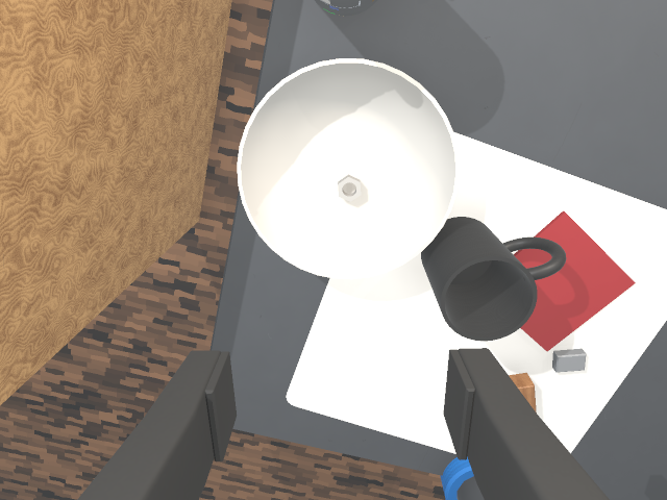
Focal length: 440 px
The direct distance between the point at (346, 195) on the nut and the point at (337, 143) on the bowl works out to 0.045 m.
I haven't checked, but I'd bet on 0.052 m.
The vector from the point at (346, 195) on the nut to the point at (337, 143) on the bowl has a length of 0.045 m.
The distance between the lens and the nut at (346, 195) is 0.382 m.
